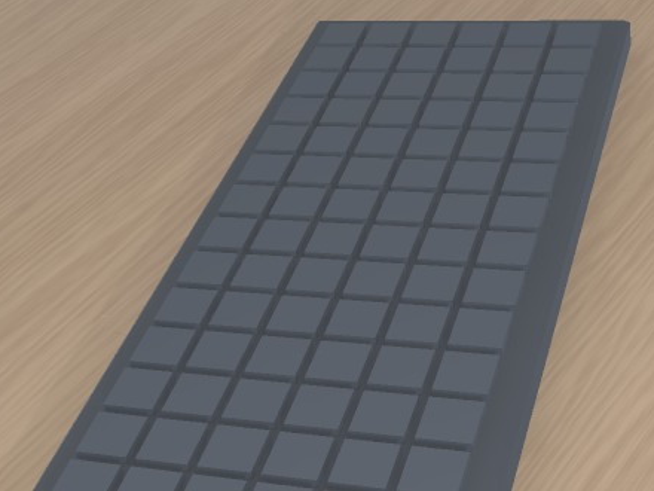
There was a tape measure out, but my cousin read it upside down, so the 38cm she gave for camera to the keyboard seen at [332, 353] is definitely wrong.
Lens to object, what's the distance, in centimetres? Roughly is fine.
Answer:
About 40cm.
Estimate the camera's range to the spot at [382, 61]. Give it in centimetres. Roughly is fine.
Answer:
Somewhere near 53cm.
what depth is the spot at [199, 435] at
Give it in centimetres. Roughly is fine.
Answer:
I'd estimate 38cm.
